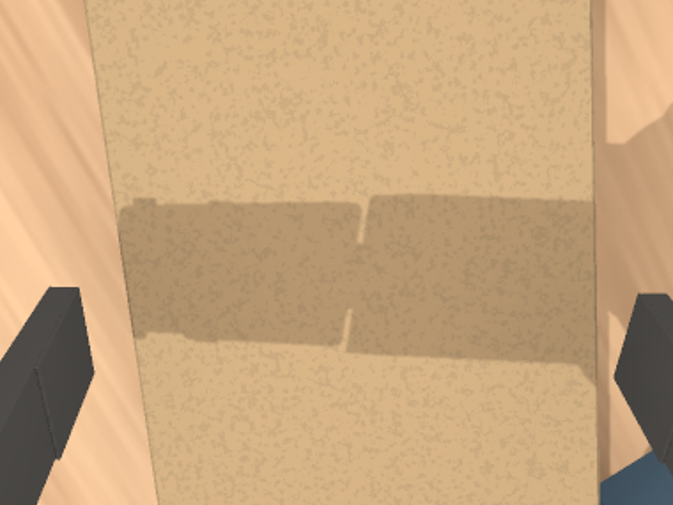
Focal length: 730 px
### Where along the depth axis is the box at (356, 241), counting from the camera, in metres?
0.153 m

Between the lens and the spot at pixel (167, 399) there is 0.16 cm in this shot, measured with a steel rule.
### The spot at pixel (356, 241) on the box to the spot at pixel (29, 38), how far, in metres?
0.096 m

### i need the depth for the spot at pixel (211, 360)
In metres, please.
0.159 m

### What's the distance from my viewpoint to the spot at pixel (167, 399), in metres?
About 0.161 m, going by the photo. Is 0.16 cm a typo?

